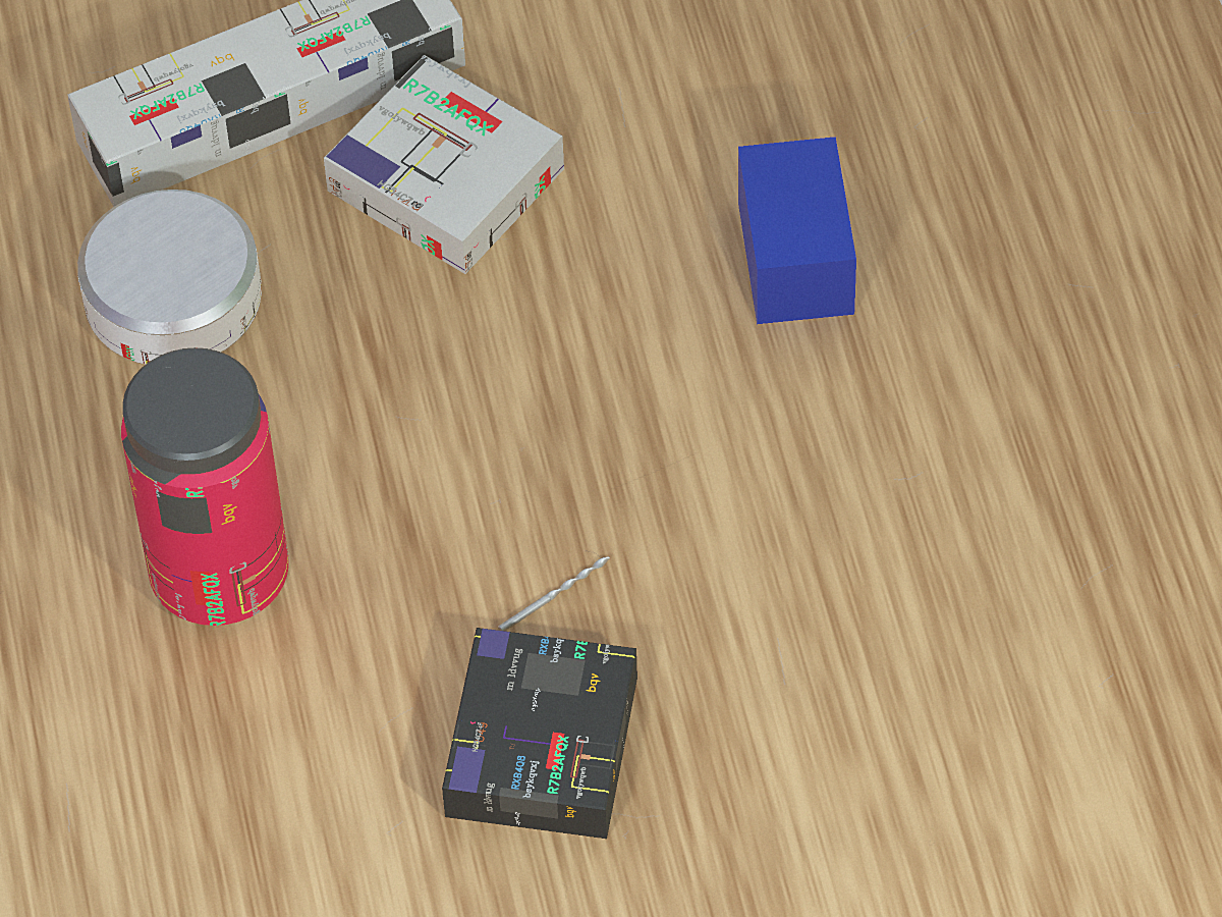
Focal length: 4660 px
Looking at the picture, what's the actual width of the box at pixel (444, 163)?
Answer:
Roughly 0.09 meters
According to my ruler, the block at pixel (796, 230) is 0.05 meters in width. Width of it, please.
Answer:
0.05 meters
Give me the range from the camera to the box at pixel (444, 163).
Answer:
Roughly 2.22 meters
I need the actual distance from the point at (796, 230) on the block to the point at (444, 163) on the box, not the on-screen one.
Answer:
Roughly 0.18 meters
